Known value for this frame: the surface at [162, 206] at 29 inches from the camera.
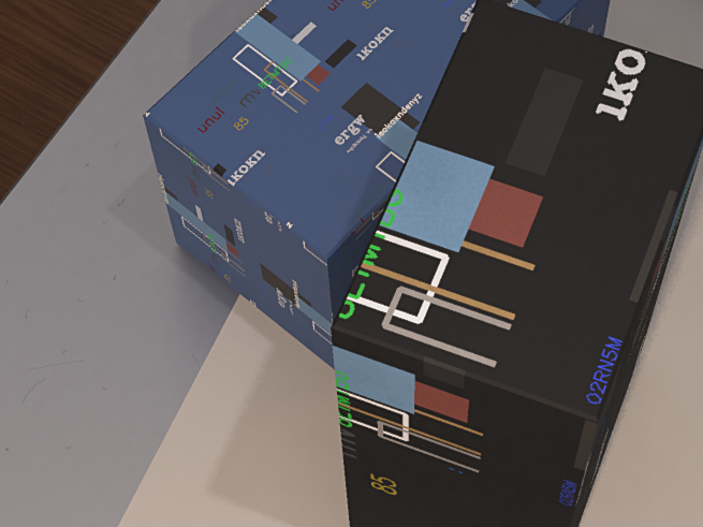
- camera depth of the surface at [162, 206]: 29 inches
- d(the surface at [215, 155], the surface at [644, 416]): 8 inches
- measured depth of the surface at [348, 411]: 21 inches
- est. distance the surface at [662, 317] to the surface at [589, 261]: 9 inches
